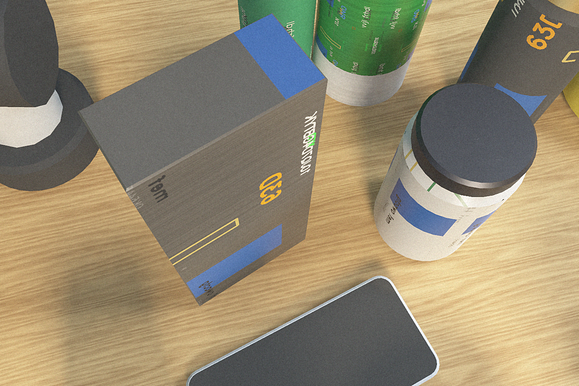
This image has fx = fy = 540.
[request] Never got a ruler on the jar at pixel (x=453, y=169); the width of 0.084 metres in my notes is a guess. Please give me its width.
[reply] 0.063 metres.
